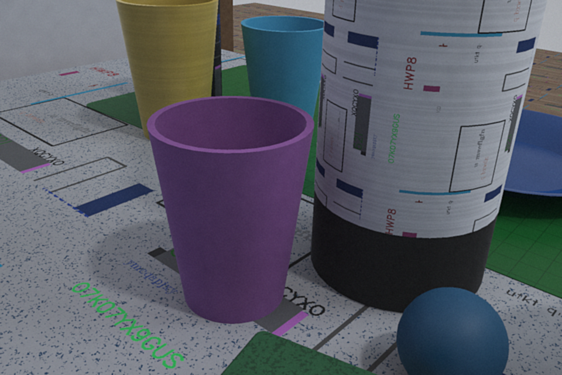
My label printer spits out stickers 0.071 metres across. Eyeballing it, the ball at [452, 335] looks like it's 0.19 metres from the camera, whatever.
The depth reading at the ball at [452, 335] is 0.186 metres.
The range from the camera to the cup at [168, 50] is 0.38 metres.
